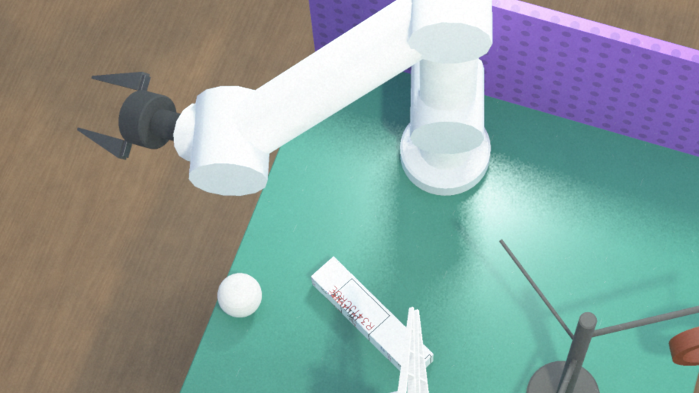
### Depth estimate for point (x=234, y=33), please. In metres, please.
3.36 meters

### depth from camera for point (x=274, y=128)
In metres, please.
1.99 meters

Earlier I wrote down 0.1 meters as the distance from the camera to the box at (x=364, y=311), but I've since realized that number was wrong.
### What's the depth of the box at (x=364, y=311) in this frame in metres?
2.2 meters

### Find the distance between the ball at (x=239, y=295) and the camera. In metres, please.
2.19 meters

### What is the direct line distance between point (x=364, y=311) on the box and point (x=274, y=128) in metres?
0.36 meters

